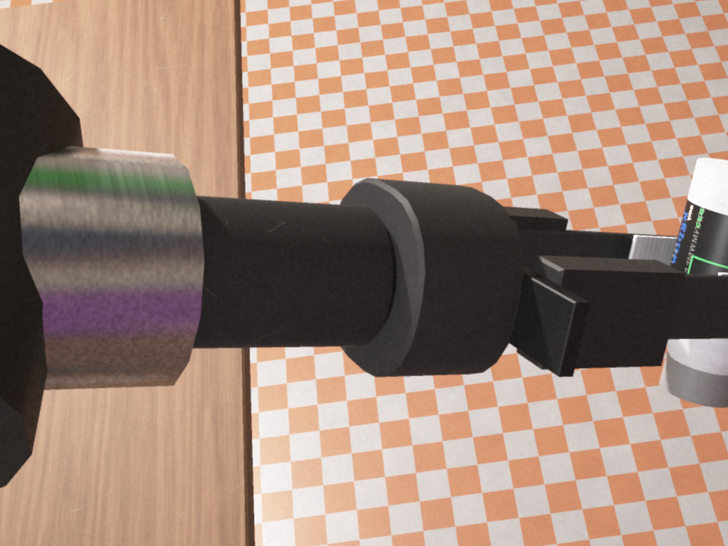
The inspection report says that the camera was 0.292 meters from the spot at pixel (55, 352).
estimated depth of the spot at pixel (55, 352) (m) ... 0.292
